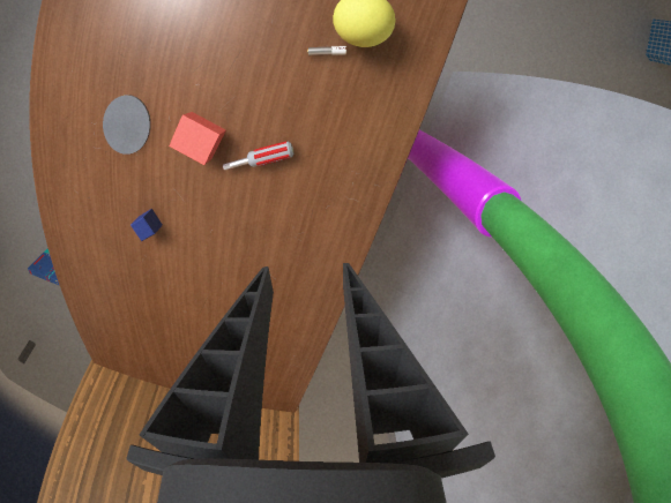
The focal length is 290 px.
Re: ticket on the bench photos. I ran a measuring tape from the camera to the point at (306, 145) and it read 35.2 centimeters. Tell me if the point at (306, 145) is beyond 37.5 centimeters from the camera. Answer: no
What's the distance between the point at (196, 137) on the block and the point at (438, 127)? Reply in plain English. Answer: Straight-line distance, the point at (196, 137) on the block to the point at (438, 127): 90.7 centimeters.
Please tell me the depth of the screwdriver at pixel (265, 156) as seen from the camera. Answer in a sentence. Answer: Relative to the camera, the screwdriver at pixel (265, 156) sits at a depth of 33.5 centimeters.
